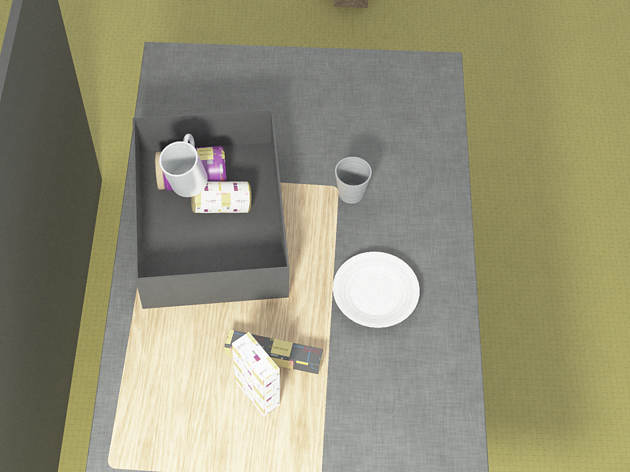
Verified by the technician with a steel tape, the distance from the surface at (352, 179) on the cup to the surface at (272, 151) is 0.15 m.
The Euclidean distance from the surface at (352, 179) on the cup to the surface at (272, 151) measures 0.15 m.
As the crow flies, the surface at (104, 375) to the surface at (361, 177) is 0.55 m.
